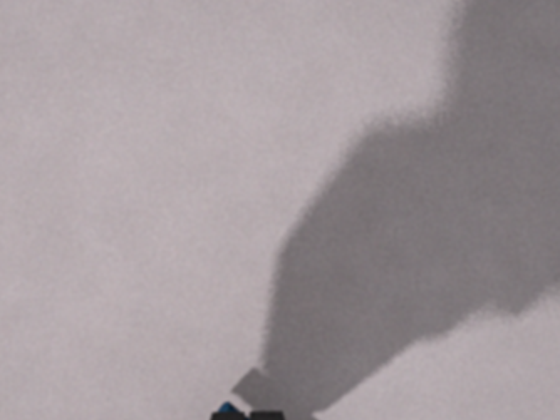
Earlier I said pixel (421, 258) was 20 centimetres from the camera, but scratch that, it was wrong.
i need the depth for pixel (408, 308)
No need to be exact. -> around 12 centimetres
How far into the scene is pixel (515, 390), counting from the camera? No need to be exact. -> around 12 centimetres
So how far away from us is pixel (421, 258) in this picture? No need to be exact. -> around 12 centimetres
